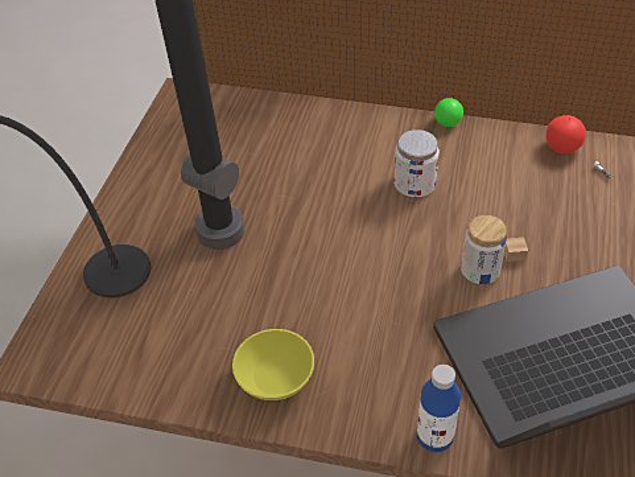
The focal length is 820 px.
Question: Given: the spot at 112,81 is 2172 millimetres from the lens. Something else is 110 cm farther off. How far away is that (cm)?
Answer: 327.2 cm

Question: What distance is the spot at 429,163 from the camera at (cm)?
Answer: Around 112.4 cm

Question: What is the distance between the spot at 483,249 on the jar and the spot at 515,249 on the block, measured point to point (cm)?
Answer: Around 8.6 cm

